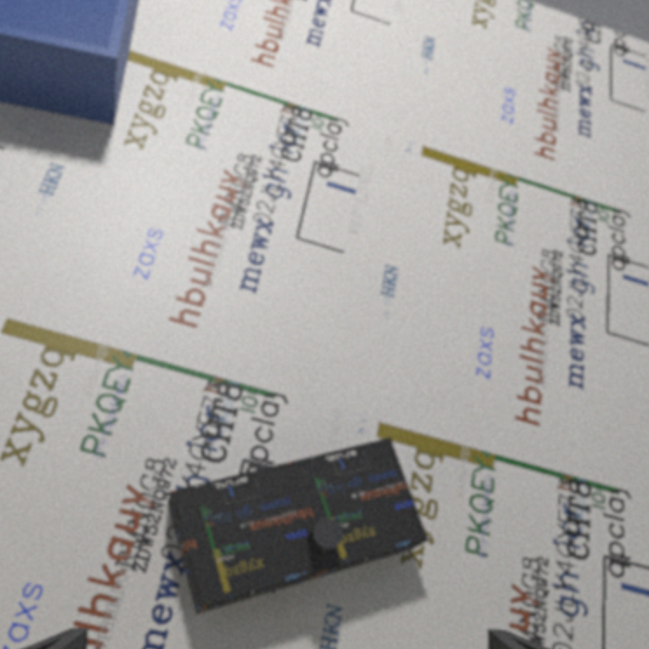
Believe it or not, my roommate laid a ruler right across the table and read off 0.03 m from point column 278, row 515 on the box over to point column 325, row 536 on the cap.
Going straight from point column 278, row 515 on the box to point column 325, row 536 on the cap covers 0.03 m.
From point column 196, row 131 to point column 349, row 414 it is 0.23 m.
